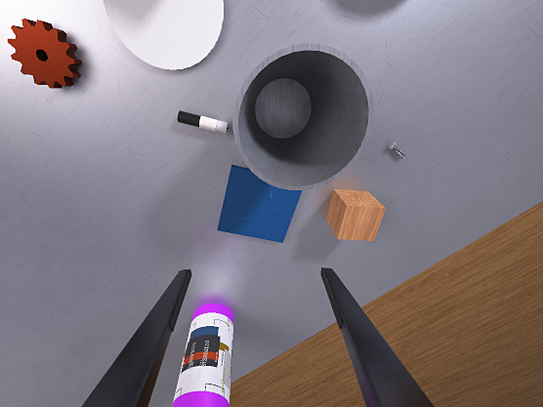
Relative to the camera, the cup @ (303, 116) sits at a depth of 0.222 metres.
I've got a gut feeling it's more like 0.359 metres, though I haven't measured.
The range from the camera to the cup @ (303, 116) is 0.222 metres.
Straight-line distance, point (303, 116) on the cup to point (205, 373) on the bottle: 0.277 metres.
